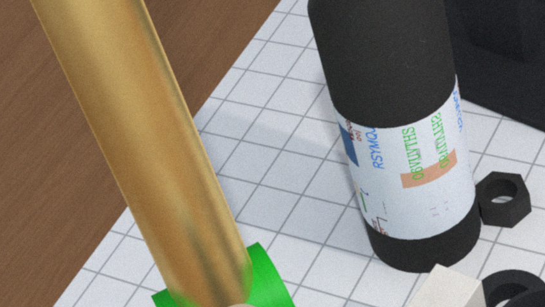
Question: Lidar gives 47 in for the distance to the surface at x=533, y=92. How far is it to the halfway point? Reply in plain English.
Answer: That comes to 23.5 in.

